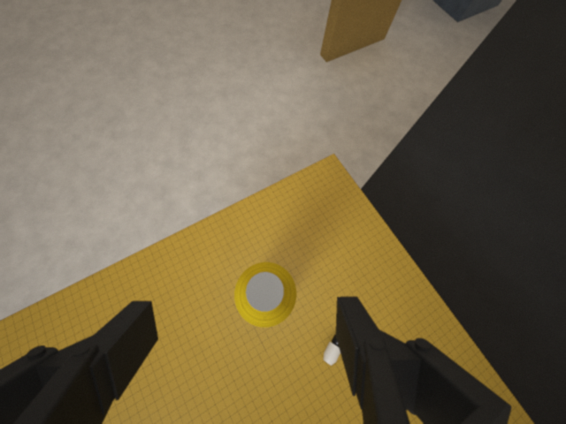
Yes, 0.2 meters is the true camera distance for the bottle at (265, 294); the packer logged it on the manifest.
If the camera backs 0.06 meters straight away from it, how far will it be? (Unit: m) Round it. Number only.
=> 0.26
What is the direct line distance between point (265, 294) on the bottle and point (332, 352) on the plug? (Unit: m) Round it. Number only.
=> 0.21
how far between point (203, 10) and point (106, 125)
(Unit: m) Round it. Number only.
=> 0.95
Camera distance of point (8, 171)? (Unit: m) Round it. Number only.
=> 1.08
